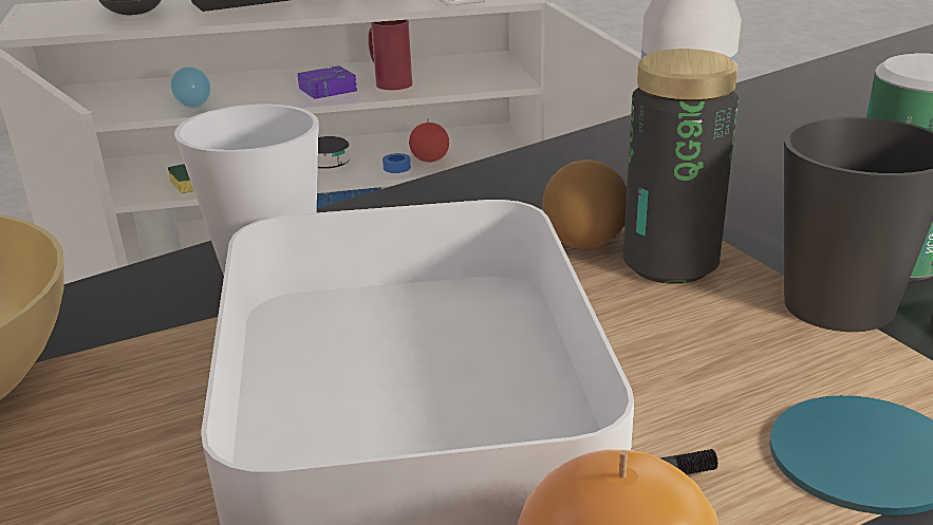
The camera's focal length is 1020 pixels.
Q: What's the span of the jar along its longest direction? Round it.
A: 14 cm
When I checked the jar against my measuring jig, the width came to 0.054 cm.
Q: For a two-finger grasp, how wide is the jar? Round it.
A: 0.054 cm can't be right. It looks like about 6 cm.
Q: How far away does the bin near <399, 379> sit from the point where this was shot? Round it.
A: 54 cm
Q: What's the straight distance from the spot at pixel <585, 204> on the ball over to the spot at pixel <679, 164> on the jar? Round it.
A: 7 cm
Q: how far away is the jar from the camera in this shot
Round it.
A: 58 cm
